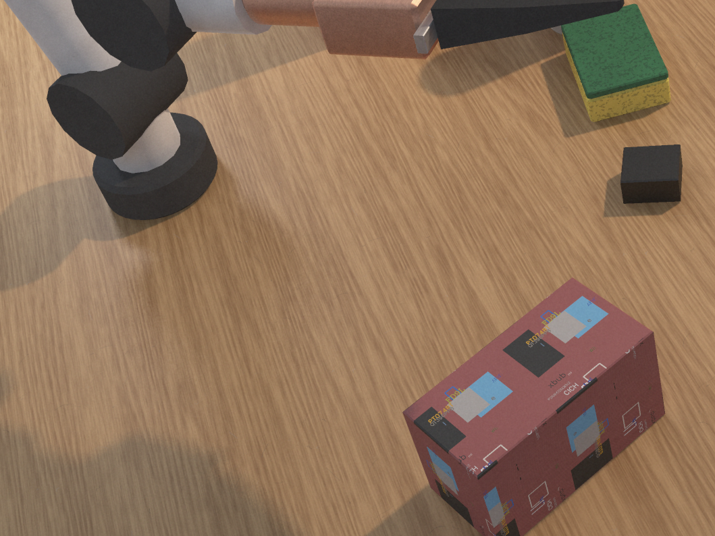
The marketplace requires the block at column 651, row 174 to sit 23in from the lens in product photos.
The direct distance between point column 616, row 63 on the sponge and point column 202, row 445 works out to 16in.
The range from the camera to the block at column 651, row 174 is 34in.
